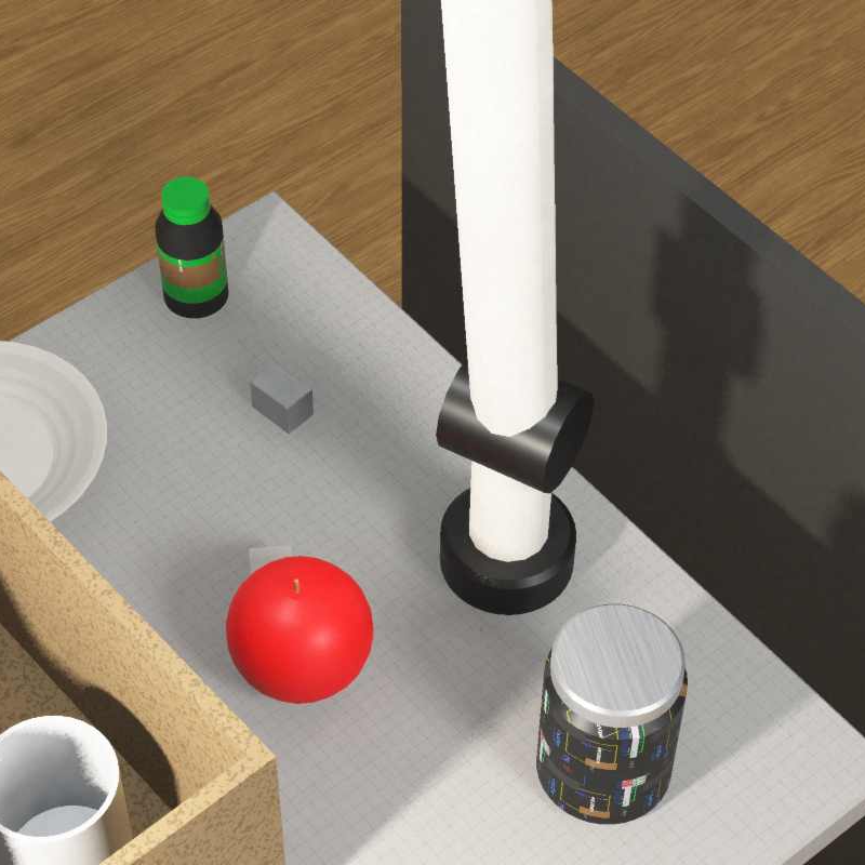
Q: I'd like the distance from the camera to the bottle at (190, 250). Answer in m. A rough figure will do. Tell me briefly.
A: Its depth is about 1.43 meters.
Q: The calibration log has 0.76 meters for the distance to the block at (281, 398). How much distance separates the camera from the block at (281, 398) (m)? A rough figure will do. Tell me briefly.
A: The answer is 0.76 meters.
